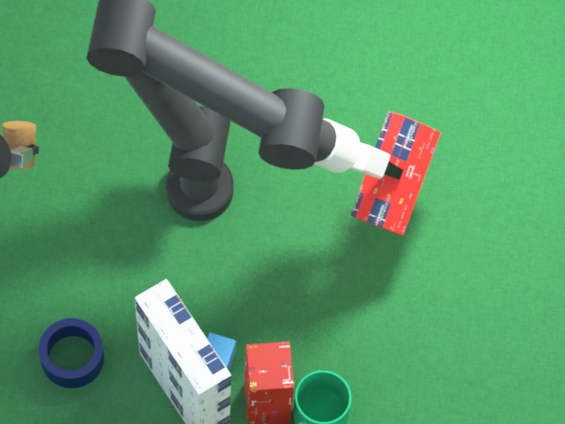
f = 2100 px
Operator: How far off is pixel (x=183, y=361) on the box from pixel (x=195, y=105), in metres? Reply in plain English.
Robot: The straight-line distance between pixel (x=183, y=361) on the box and pixel (x=195, y=105) is 0.4 m.
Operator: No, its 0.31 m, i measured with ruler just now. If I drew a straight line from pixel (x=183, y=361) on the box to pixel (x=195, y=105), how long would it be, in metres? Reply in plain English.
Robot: From pixel (x=183, y=361) on the box to pixel (x=195, y=105) it is 0.31 m.
